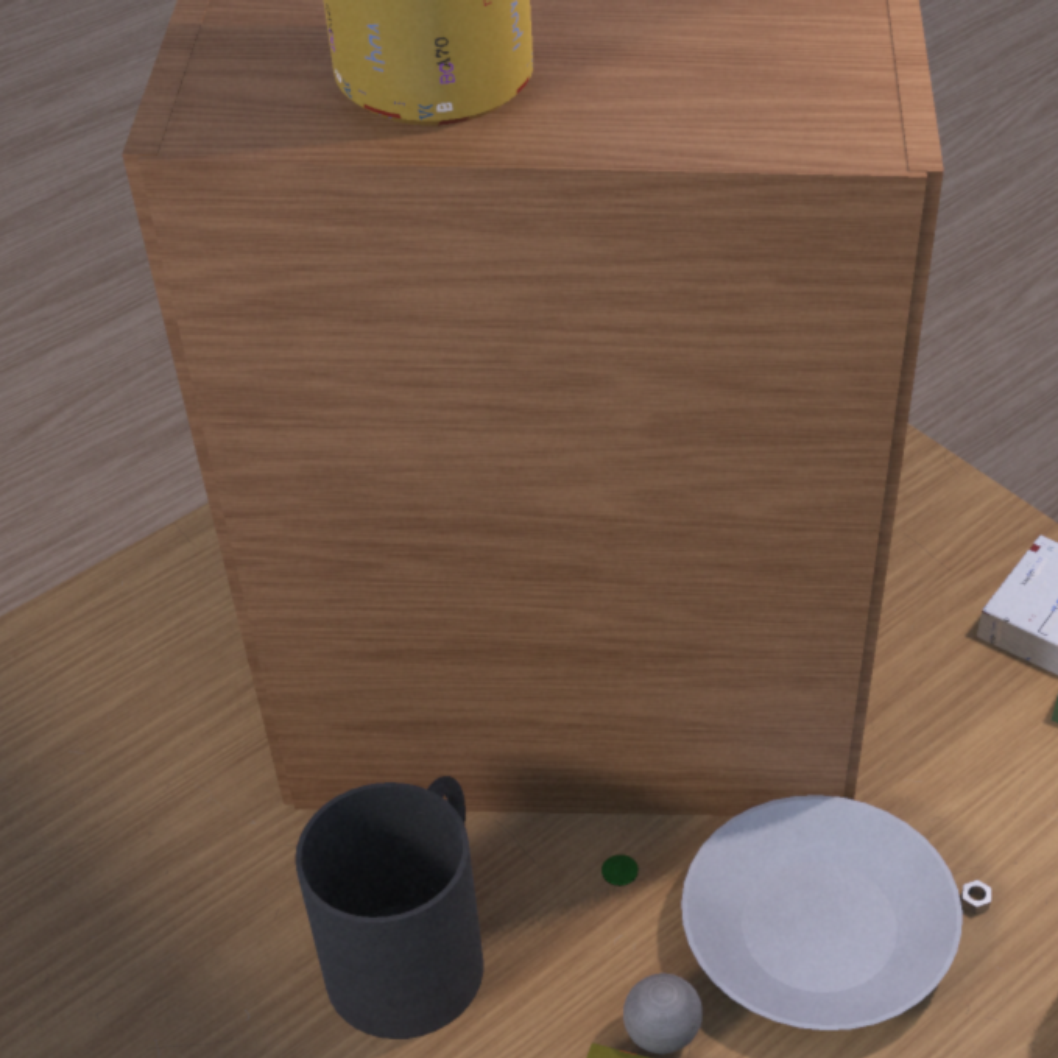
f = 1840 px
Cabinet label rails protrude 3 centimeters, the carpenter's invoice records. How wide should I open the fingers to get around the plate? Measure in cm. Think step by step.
Distance ≈ 103.8 cm
Endpoints: (683, 912), (960, 912)
Size in the image = 960 − 683 = 277 px
True size = distance × size in the image / focal length = 103.8 × 277 / 1840 = 15.6 cm
